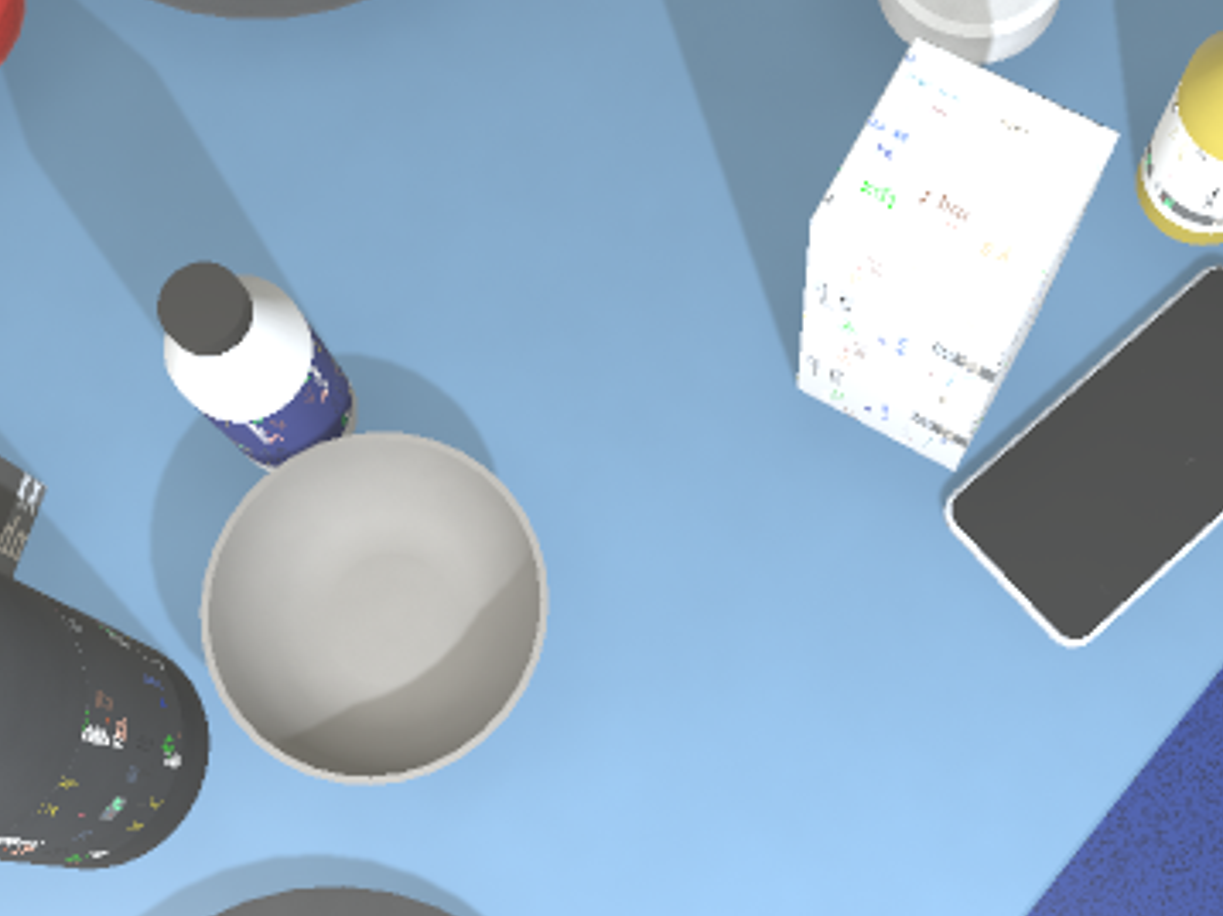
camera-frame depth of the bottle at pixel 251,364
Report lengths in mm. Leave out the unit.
708

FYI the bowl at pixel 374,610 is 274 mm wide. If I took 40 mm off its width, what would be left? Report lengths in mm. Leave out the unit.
234

